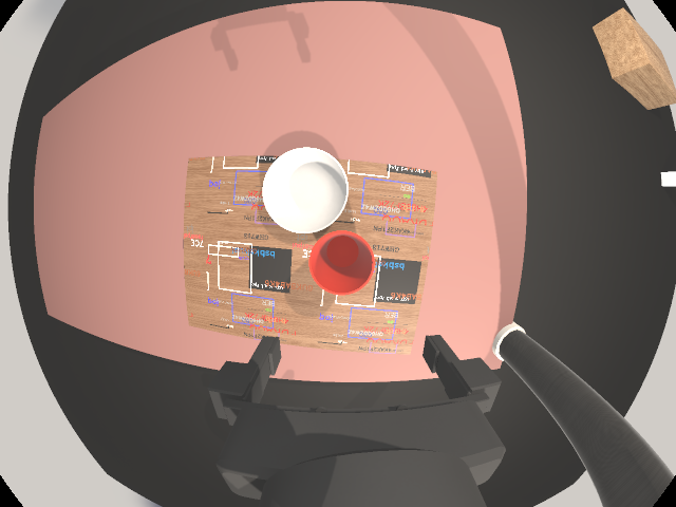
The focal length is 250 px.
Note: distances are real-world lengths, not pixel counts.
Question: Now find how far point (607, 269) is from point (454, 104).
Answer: Approximately 1.882 metres

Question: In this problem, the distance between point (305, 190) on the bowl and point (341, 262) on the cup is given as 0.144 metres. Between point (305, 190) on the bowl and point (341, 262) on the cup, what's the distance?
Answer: 0.144 metres

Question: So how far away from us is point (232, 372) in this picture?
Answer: Approximately 0.111 metres

